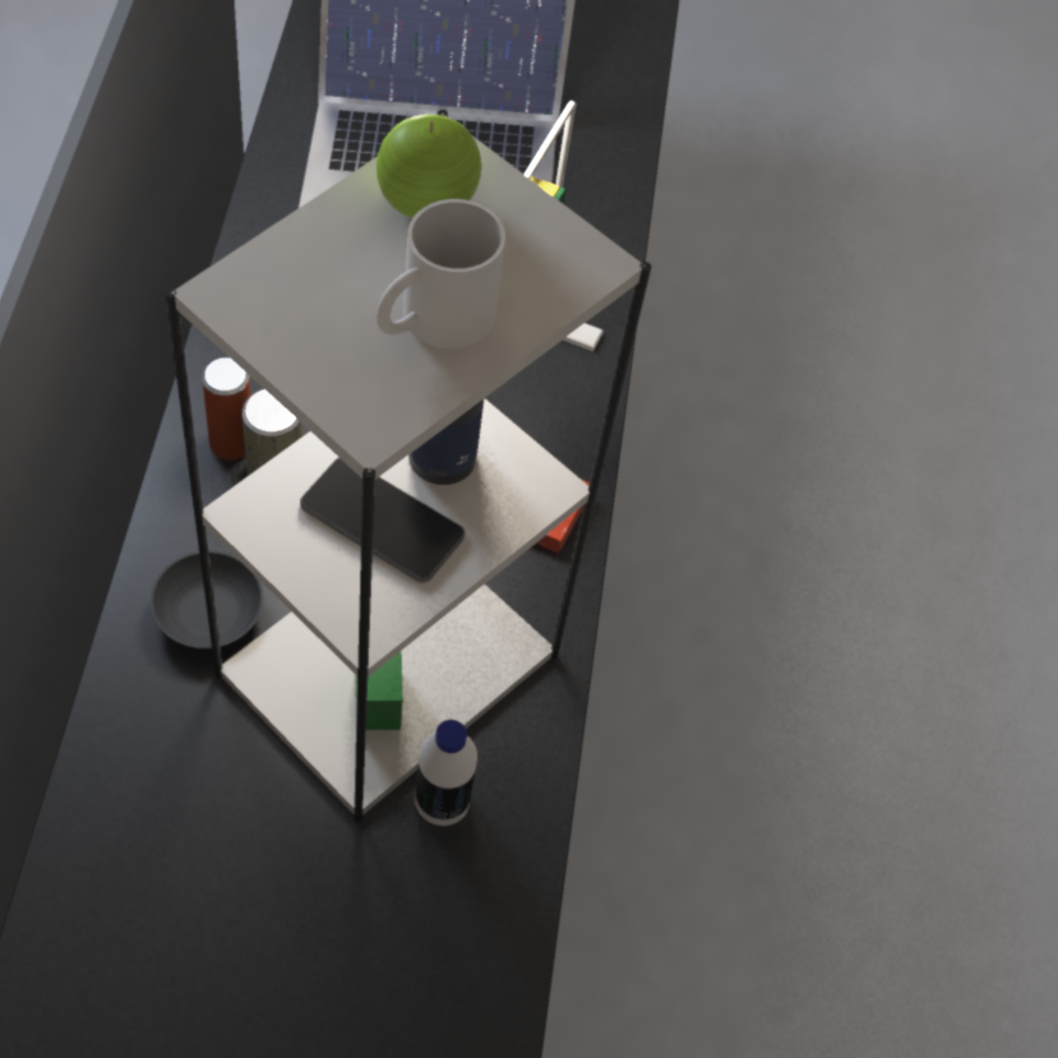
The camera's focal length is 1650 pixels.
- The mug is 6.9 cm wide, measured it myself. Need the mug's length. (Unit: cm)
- 10.7 cm
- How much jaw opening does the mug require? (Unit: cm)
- 6.9 cm
